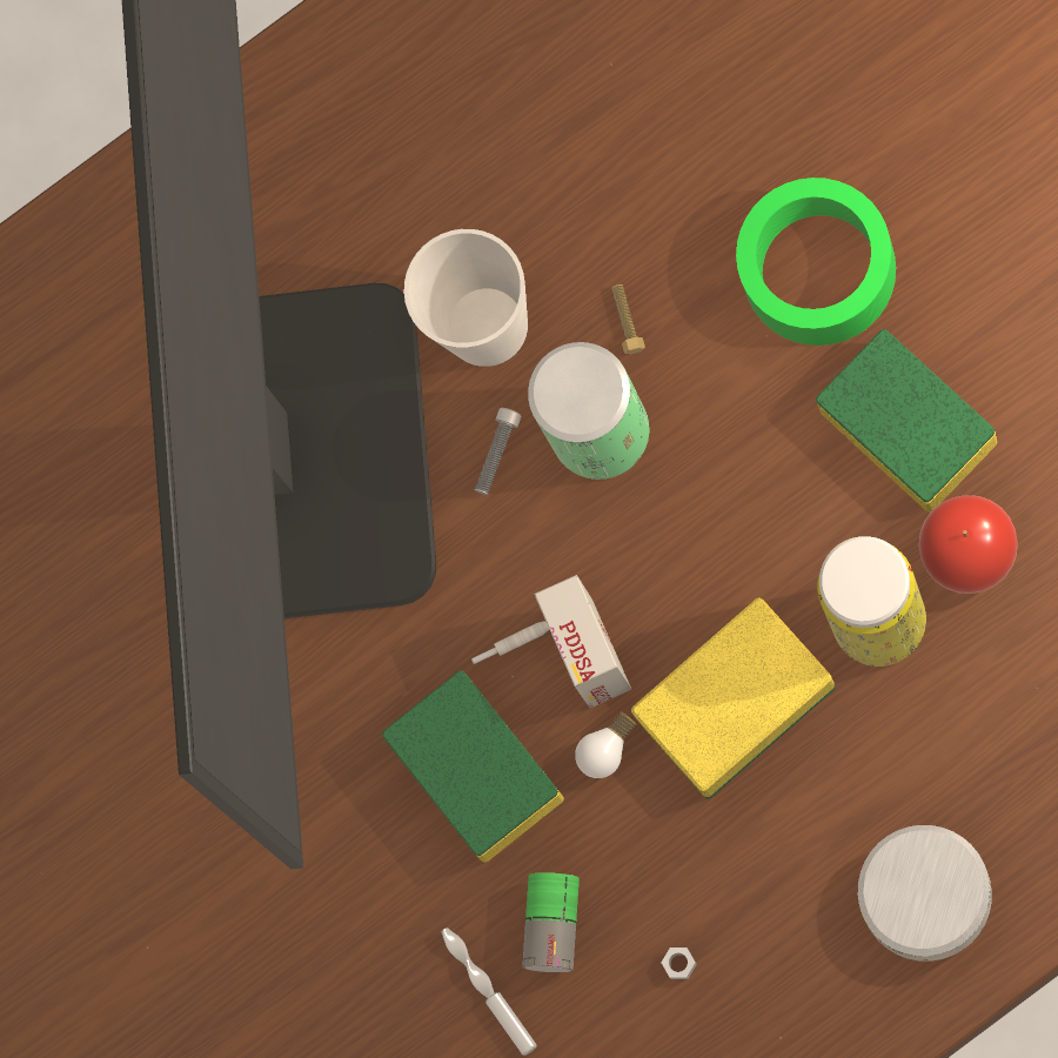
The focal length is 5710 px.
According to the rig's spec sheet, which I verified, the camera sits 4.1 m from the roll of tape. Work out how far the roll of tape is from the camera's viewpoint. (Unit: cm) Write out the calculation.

Distance from the camera = 410.0 cm (your figure)
Answer: 410.0 cm
